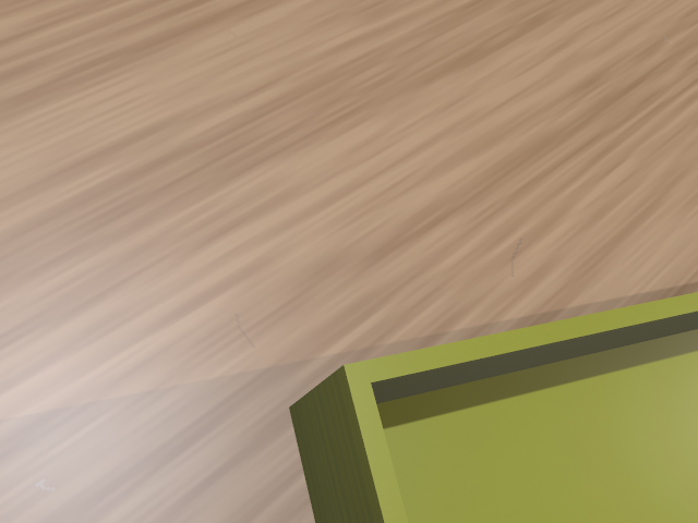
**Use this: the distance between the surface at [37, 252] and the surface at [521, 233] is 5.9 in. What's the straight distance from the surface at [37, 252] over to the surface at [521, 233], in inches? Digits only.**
5.9

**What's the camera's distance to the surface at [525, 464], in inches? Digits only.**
7.6

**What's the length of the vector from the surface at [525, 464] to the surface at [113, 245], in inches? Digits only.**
5.2

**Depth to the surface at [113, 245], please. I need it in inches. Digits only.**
7.3

